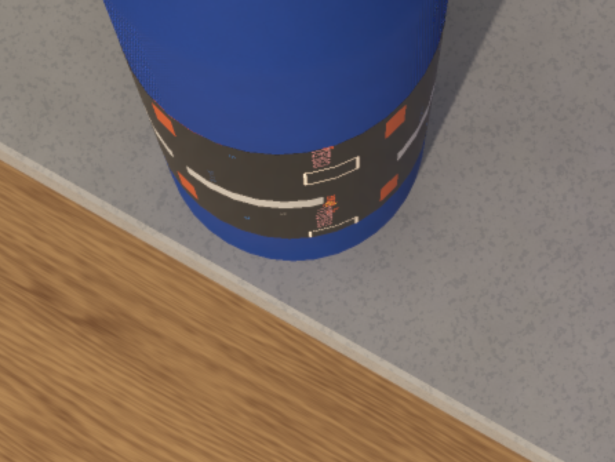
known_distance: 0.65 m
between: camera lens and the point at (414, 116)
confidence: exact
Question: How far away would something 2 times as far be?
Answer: It works out to 1.3 m.

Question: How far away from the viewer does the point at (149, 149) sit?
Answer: 0.794 m from the camera.

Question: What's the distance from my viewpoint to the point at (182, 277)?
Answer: 1.53 m from the camera.

